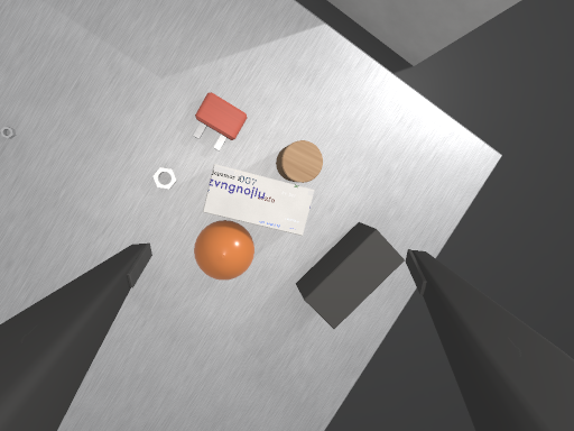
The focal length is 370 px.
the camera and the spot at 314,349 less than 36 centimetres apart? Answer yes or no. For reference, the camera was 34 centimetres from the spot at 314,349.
yes
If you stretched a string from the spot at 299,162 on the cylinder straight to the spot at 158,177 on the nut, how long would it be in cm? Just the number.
11.7
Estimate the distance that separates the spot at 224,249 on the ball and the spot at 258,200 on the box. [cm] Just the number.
4.4
